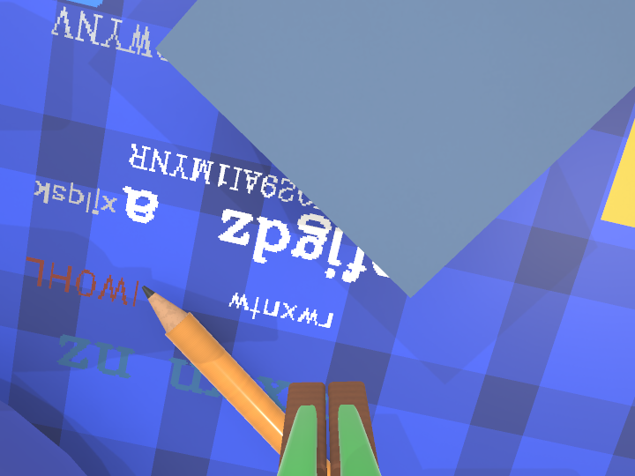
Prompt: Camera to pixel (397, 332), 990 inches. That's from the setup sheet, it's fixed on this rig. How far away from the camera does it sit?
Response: That 990 inches doesn't fit this picture. I'd estimate 6.1 inches.

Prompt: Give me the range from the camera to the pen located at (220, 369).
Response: 5.8 inches

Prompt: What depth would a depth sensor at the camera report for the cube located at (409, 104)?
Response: 3.2 inches

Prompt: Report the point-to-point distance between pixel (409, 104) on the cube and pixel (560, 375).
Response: 4.7 inches

